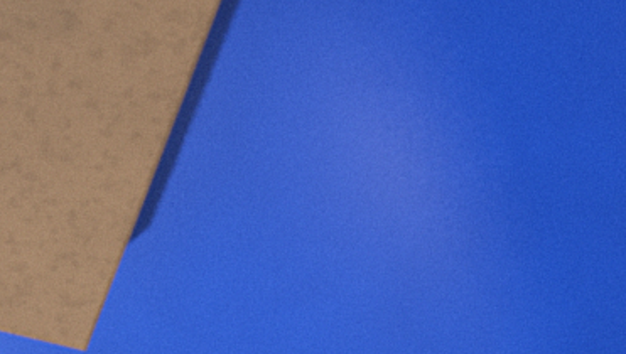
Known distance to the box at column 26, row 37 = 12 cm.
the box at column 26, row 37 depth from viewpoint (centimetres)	12
